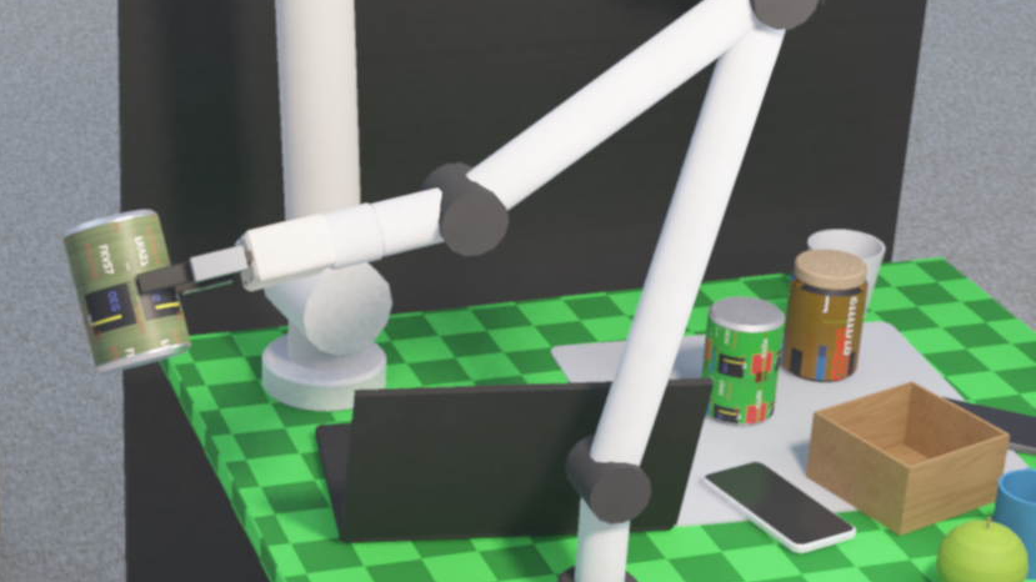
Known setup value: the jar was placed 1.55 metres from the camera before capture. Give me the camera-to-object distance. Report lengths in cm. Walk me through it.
Distance ≈ 155.0 cm, as given
No estimate is needed, so the answer is 155.0 cm.
